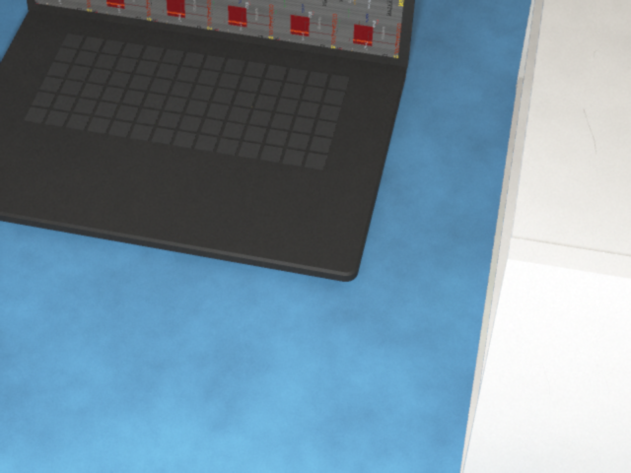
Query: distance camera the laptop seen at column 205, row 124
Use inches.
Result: 41
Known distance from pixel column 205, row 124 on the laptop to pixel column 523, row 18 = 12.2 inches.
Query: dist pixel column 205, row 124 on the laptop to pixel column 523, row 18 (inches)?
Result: 12.2
